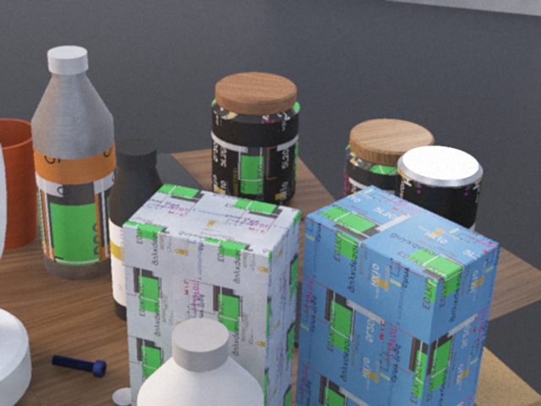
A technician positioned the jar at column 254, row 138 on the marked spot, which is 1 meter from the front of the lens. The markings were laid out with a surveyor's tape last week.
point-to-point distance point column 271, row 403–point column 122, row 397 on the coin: 0.15 meters
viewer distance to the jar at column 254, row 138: 1 meter
